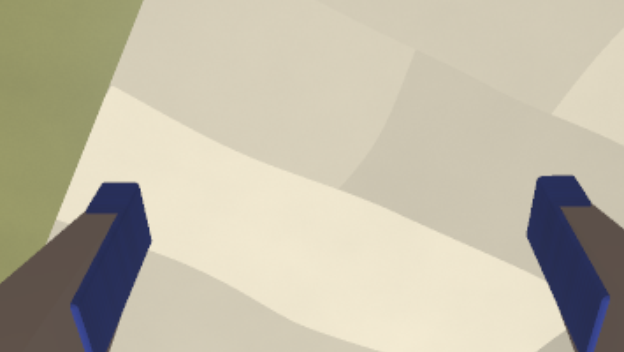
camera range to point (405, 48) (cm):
16
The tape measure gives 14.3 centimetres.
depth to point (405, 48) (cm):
14.3
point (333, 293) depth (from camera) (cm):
18.7
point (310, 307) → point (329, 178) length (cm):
5
